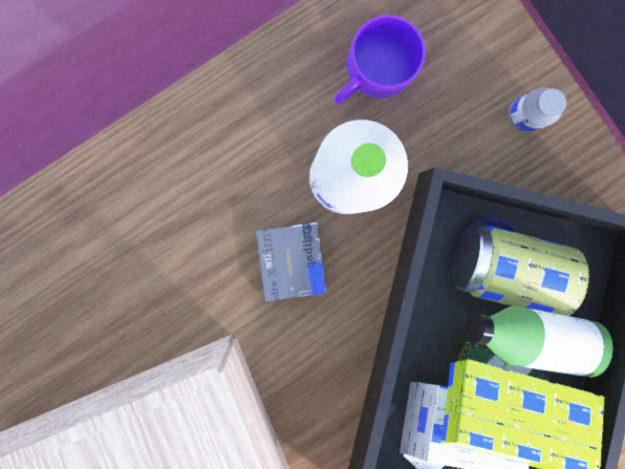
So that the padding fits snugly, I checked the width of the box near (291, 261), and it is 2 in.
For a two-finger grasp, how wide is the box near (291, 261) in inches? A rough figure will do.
2 in
